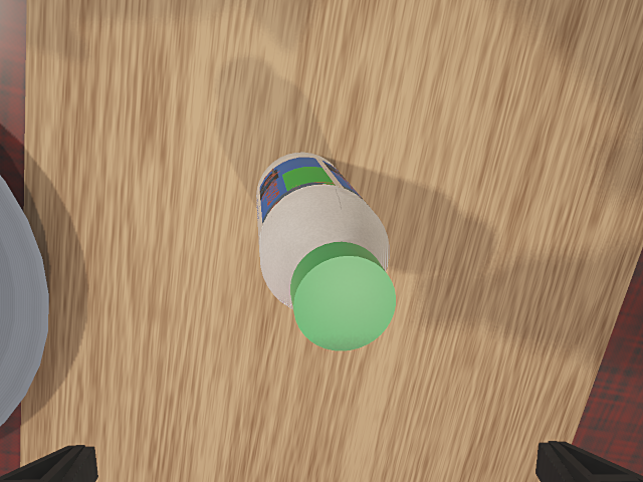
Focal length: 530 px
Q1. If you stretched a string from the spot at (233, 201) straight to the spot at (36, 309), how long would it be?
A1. ~11 cm

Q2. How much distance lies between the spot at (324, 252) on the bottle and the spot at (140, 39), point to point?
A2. ~16.1 cm

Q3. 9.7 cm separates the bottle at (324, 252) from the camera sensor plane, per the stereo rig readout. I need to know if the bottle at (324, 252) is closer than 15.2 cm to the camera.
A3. yes

